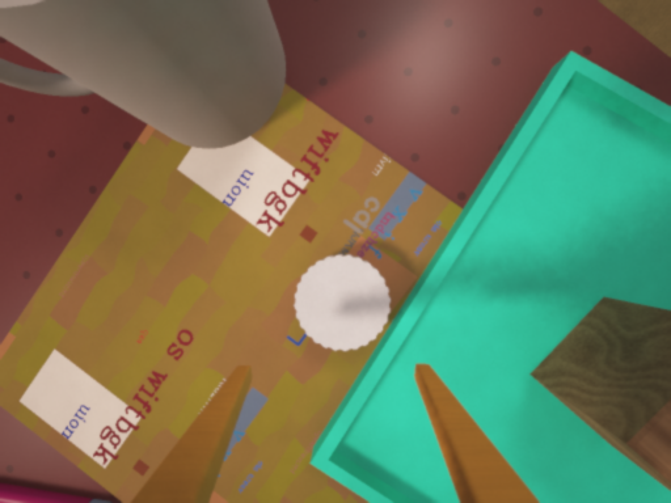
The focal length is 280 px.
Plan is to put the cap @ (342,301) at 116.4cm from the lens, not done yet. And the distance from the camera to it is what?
14.3cm
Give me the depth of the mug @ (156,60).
9.3cm
